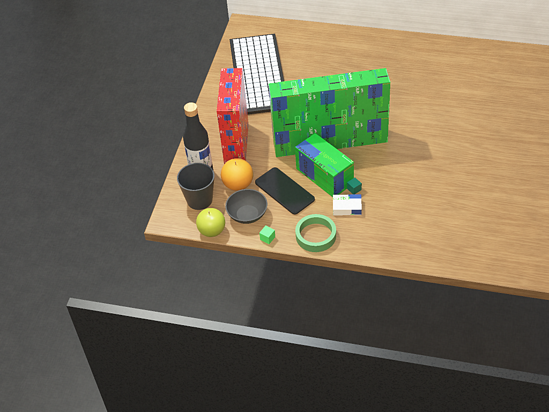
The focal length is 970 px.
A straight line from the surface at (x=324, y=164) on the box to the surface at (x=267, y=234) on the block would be 0.2 meters long.
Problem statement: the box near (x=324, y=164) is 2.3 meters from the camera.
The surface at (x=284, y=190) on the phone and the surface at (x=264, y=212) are 0.1 meters apart.
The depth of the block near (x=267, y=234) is 2.2 meters.
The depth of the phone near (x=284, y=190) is 2.4 meters.
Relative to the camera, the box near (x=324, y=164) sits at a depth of 2.3 meters.
